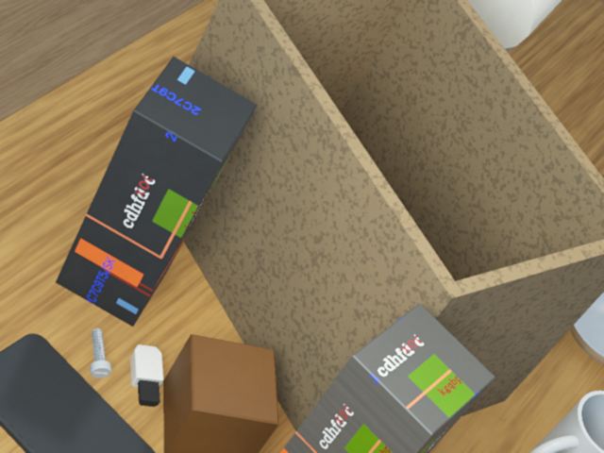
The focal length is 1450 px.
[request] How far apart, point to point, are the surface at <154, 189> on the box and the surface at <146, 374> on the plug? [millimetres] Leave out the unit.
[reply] 147
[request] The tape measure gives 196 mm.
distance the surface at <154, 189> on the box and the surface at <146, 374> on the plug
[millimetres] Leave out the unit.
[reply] 196
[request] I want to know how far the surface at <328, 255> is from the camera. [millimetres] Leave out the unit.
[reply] 1371
